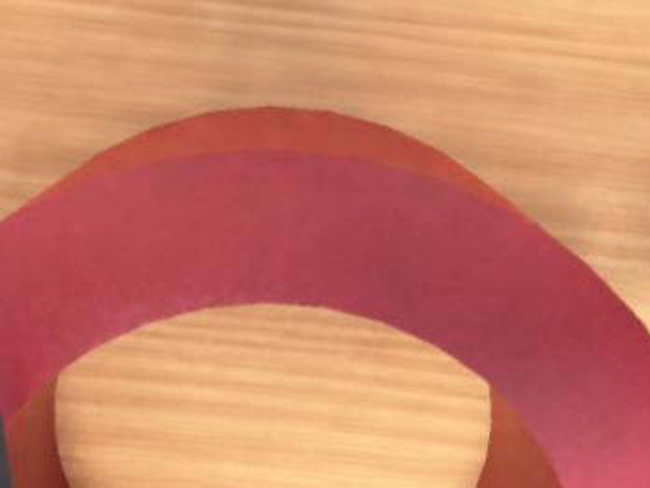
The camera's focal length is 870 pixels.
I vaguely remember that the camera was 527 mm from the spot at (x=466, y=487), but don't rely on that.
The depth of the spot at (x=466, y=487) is 156 mm.
